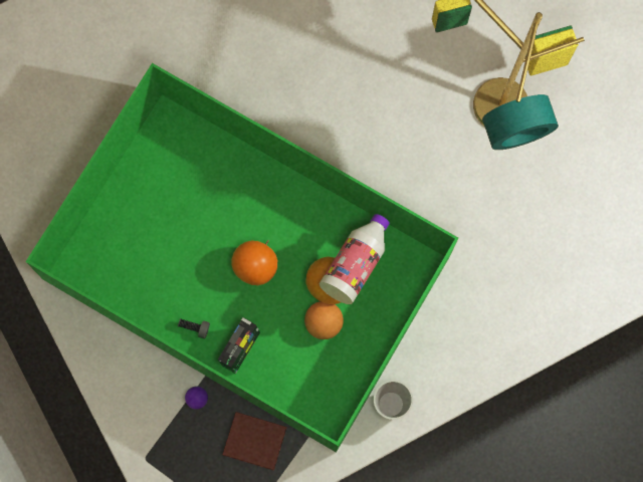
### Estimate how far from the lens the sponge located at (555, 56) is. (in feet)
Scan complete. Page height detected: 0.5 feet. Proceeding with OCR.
Approximately 8.6 feet

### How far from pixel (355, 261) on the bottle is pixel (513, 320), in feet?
Approximately 1.1 feet

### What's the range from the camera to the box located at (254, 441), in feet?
Approximately 8.9 feet

